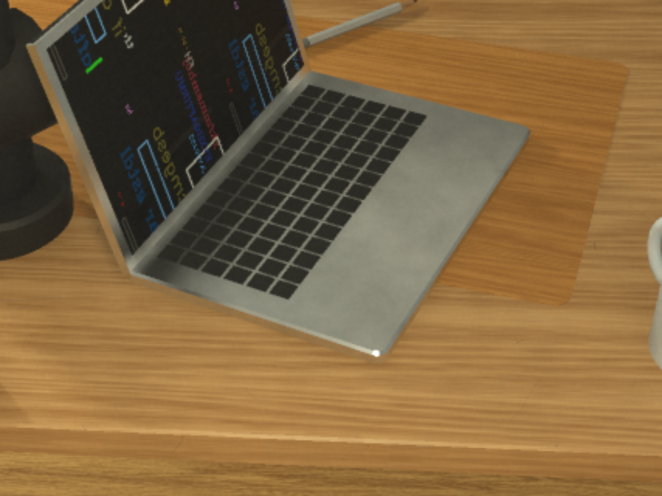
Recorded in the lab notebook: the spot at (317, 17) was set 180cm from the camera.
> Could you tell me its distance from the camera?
I'll go with the given 180cm.
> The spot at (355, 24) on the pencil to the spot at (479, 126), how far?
Straight line: 25.9cm.
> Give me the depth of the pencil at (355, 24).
176.8cm from the camera.
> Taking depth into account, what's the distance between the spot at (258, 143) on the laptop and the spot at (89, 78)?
It comes to 27.1cm.
